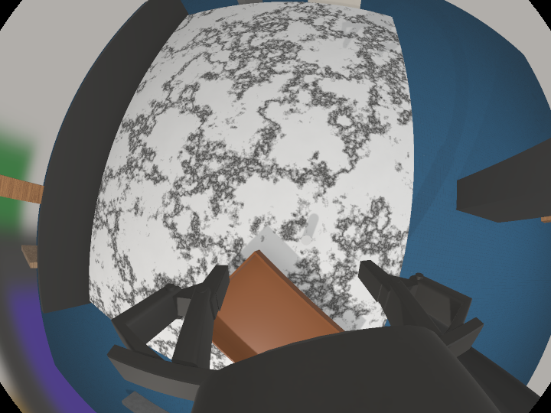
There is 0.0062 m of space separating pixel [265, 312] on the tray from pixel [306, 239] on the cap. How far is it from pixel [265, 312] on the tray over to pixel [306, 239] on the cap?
It looks closer to 0.18 m, so I'd double-check that 0.0062 m.
